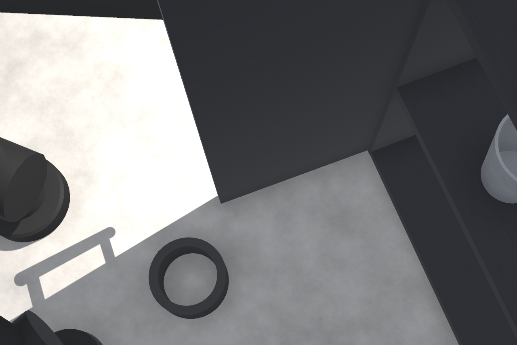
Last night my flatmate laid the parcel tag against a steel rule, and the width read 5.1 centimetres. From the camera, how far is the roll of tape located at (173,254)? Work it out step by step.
True size ~ 9.8 cm
Opposite edges: (153, 296), (223, 261)
Size in the image = sqrt((223 - 153)**2 + (296 - 261)**2) = 78 px
Focal length ~ 680 px
Distance from the camera = focal length * true size / size in the image = 680 * 9.8 / 78 = 85.4 cm
